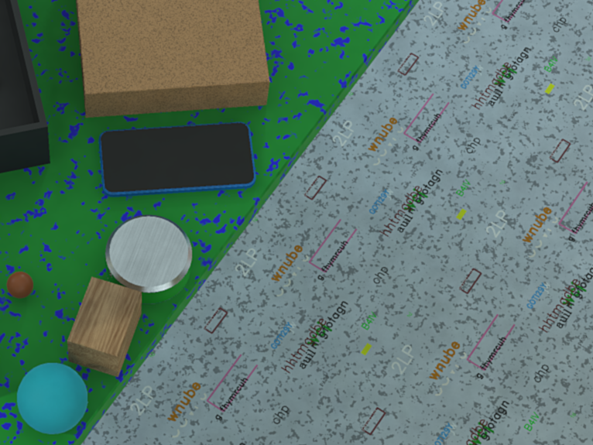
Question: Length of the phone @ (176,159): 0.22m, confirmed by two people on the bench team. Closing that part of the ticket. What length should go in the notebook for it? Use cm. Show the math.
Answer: Actual size = 22.0 cm, as given
No estimate is needed, so the answer is 22.0 cm.
